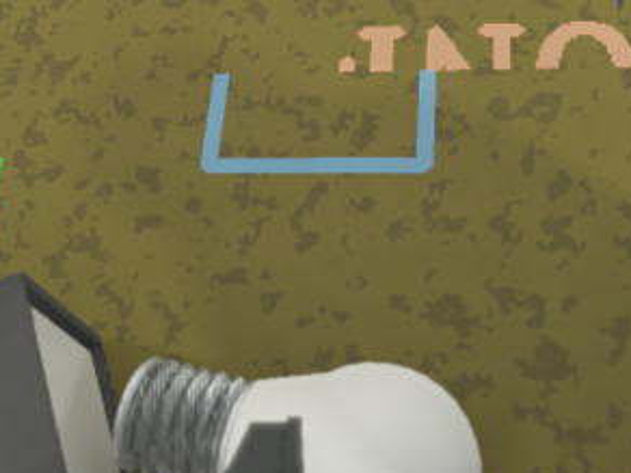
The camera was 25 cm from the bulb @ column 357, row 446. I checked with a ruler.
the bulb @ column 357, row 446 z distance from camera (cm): 25
